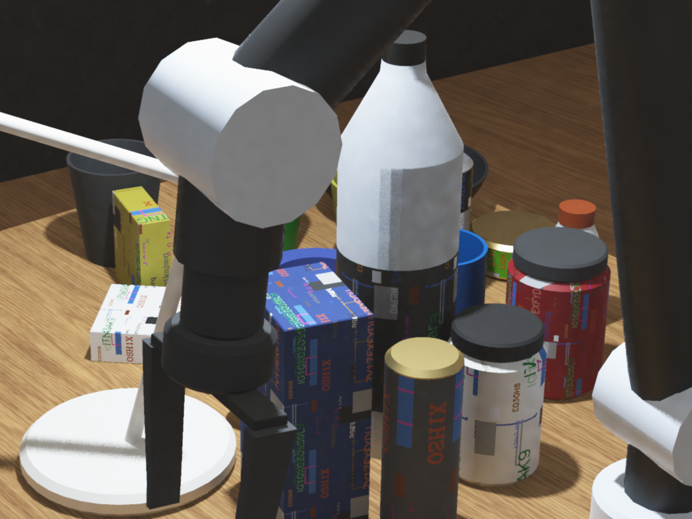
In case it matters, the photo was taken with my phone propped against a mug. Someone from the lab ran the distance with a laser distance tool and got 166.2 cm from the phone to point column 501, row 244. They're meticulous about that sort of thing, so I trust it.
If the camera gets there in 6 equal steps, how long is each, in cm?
27.7 cm
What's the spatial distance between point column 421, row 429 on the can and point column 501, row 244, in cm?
44.9 cm
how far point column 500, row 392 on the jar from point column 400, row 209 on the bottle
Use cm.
15.5 cm
